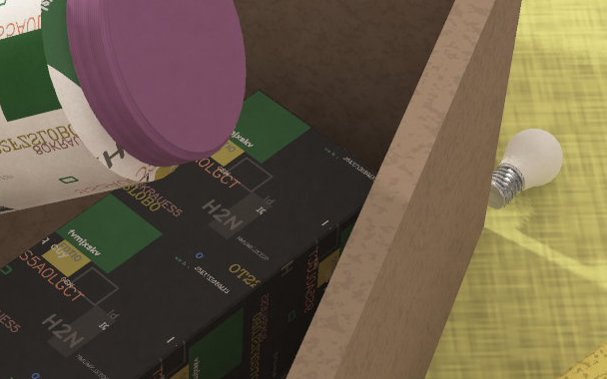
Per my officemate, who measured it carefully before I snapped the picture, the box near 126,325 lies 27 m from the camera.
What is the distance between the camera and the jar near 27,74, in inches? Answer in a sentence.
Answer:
It's roughly 22.1 inches from the lens.
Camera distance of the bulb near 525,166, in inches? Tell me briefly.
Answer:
About 32.2 inches.
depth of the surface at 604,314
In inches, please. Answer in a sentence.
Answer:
I'd say 31.2 inches.
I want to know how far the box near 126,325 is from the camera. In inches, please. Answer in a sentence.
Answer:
Roughly 26.6 inches. The 27 m figure must have the wrong number or unit.
